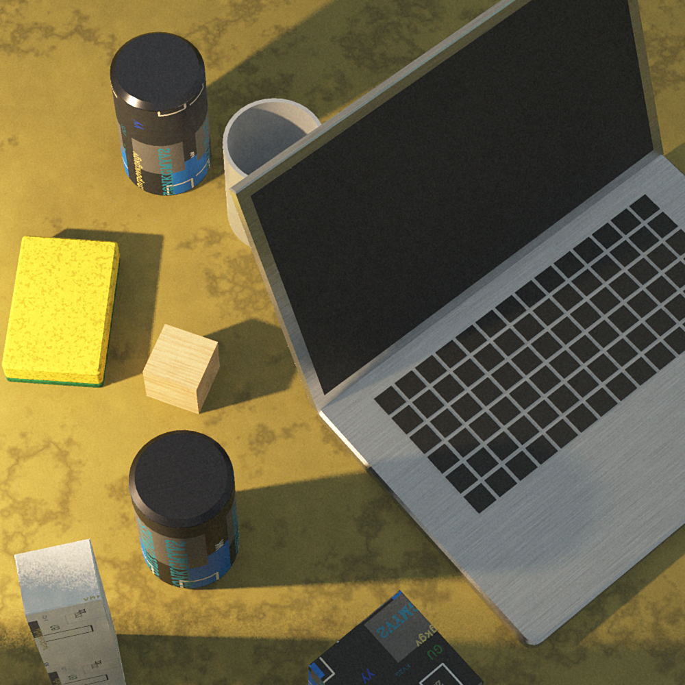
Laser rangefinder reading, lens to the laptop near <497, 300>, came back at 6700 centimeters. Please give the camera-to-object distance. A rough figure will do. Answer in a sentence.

6700 centimeters can't be right. It looks like about 139 centimeters.

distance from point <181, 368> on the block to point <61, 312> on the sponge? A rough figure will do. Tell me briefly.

Estimated: 10 centimeters.

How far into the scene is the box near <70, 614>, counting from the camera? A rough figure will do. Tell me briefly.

Around 112 centimeters.

